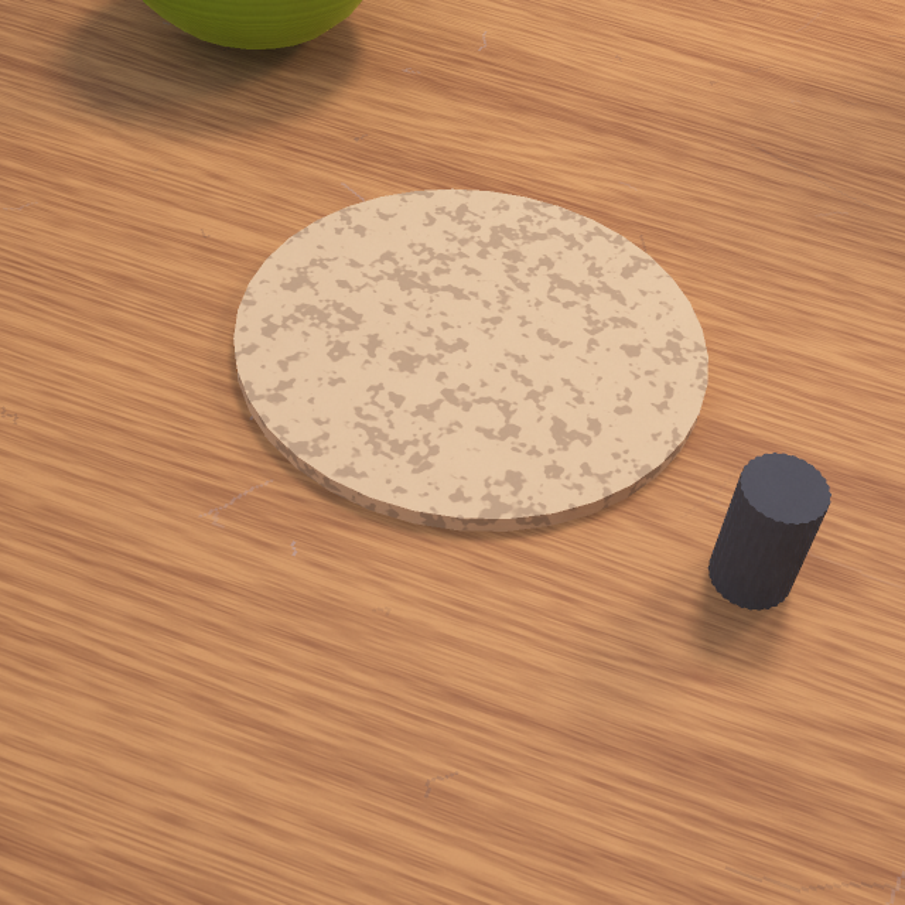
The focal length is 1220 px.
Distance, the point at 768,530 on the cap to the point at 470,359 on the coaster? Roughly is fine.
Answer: about 8 cm
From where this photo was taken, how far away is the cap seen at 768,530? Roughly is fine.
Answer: about 22 cm
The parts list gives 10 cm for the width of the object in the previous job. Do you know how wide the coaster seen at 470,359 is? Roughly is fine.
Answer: about 10 cm
